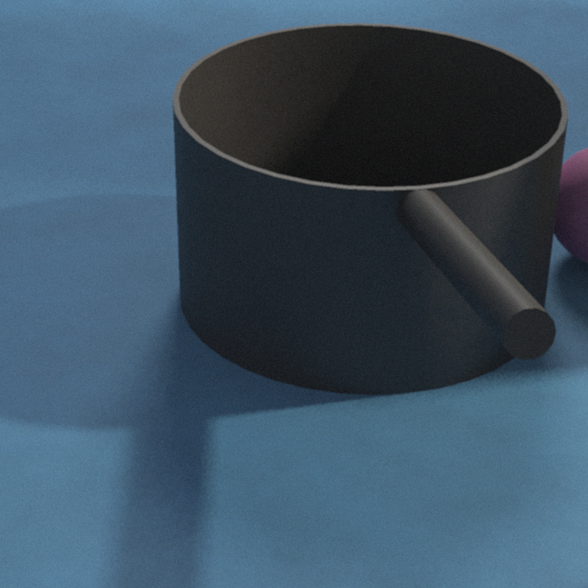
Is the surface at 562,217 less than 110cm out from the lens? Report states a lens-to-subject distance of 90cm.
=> Yes.
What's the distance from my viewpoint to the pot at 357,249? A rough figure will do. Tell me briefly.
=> 79cm.
